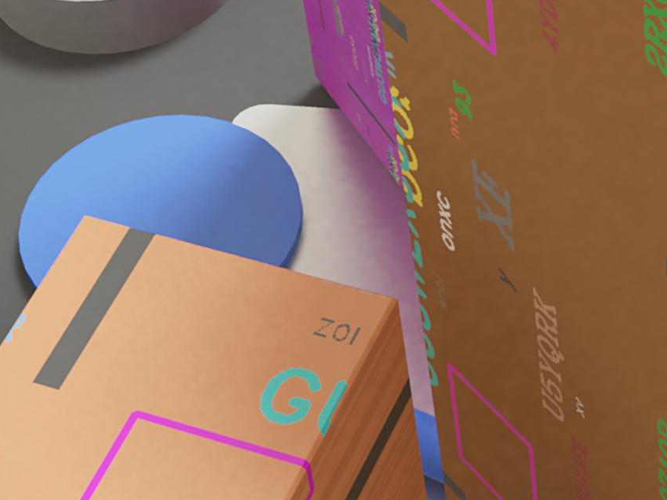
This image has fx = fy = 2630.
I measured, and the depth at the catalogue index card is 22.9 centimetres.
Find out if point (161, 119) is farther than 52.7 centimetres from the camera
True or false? true
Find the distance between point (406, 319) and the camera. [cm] 77.5 centimetres
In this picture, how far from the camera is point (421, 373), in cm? 76.1 centimetres
